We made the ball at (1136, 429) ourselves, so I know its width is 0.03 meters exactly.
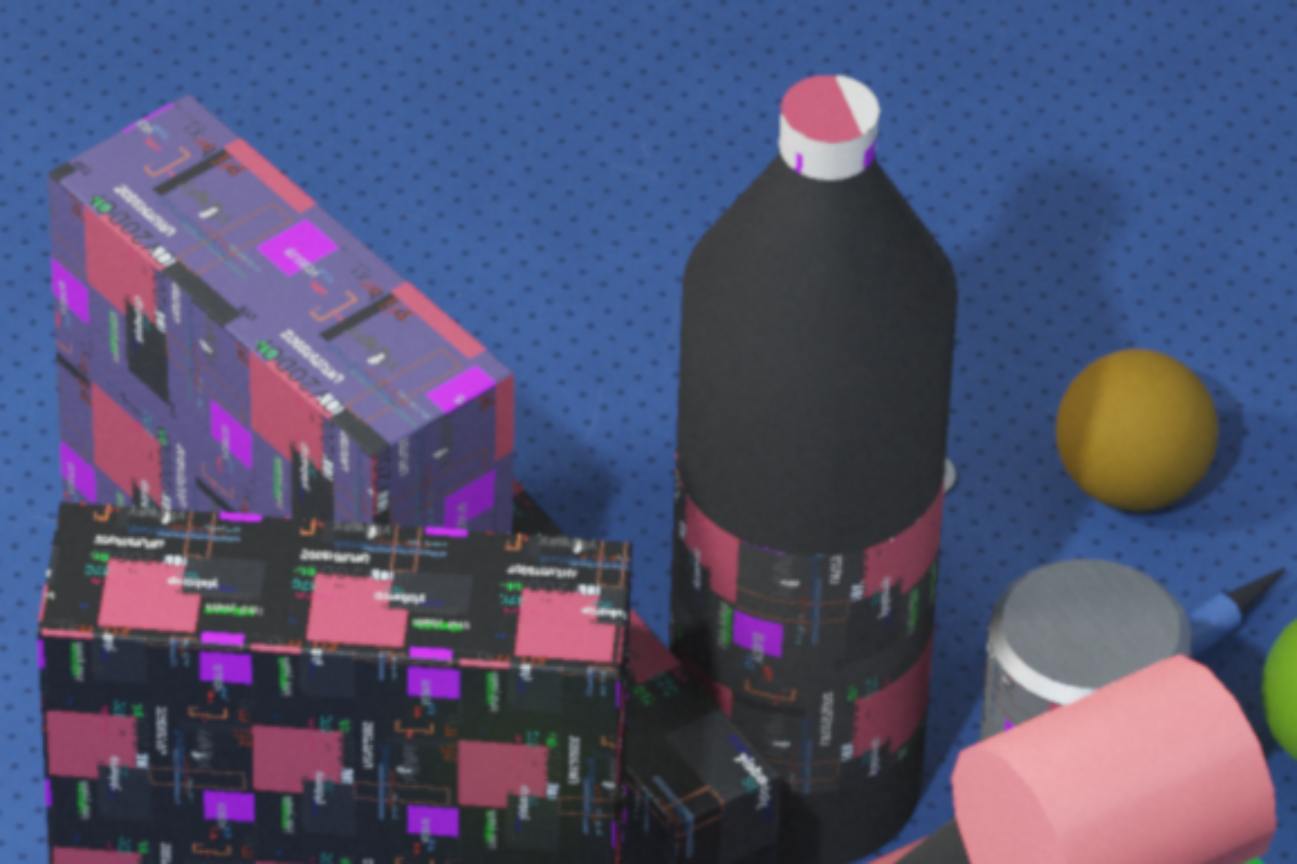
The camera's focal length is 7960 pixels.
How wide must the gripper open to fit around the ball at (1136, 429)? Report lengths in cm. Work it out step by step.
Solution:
Actual size = 3.0 cm (given)
There's nothing to calculate: the width is 3.0 cm.
